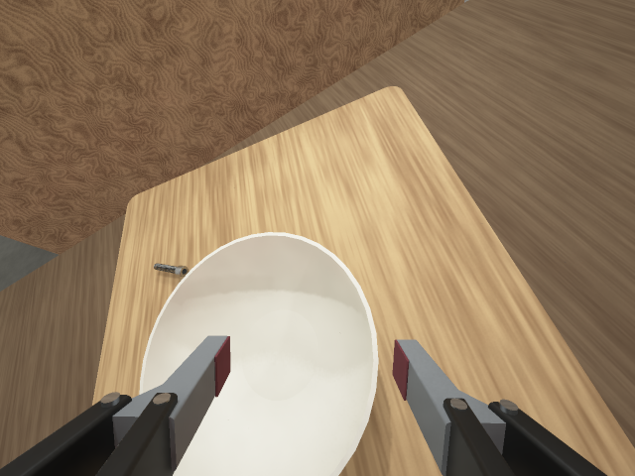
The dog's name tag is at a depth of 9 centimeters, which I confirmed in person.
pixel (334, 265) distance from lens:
20.3 centimeters
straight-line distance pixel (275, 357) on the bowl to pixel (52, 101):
55 centimeters
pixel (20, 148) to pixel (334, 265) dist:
61.3 centimeters
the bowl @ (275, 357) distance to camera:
23 centimeters
